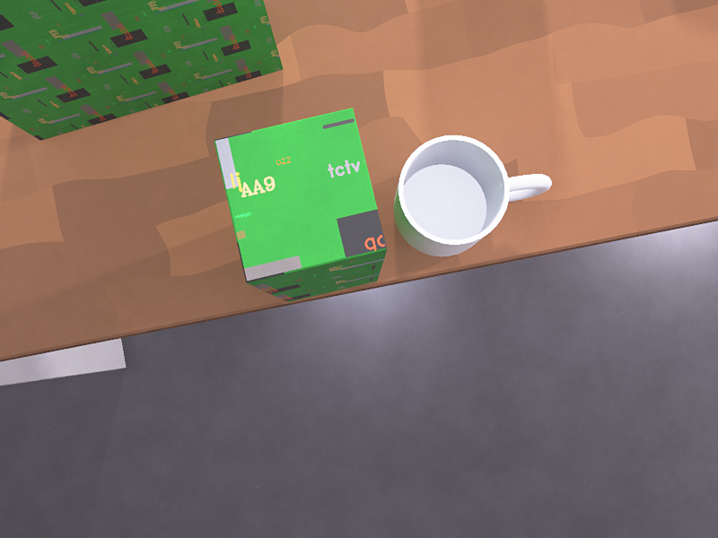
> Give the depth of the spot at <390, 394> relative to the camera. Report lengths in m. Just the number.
1.327
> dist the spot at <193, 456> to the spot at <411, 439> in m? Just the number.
0.387
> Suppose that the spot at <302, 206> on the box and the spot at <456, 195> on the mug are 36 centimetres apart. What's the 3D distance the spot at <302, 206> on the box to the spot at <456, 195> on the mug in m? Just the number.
0.36
